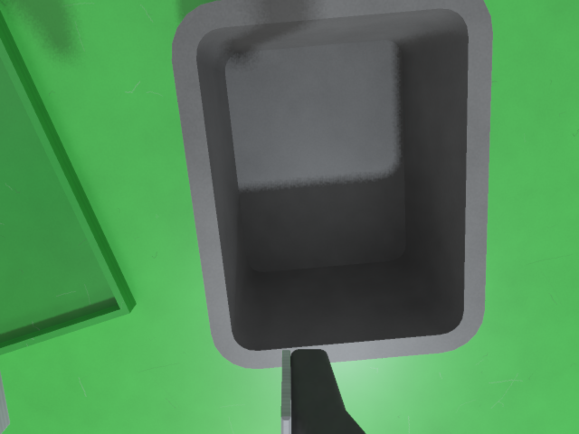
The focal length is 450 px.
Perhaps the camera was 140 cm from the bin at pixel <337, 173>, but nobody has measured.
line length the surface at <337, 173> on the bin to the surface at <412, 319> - 8.7 cm
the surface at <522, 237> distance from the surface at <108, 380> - 25.4 cm
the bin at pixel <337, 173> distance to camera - 23.8 cm
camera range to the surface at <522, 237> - 25.2 cm
